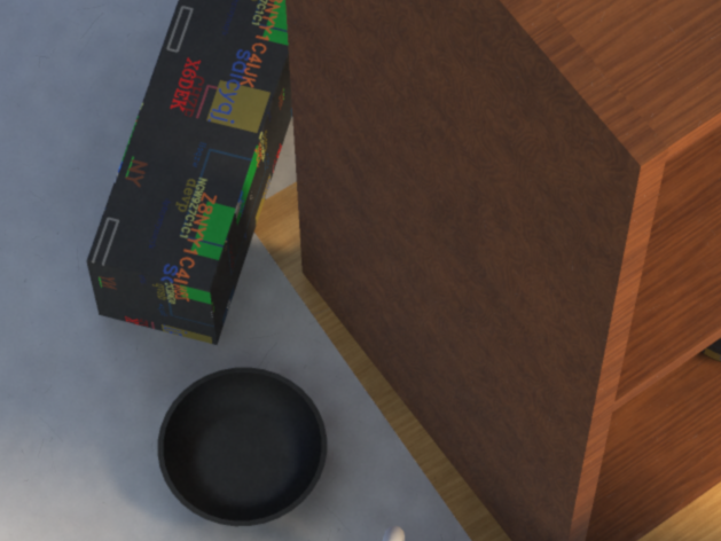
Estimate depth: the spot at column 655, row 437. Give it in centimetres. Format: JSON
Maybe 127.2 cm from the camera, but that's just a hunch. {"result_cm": 146.4}
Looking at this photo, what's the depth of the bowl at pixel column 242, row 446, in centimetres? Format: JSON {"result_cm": 147.2}
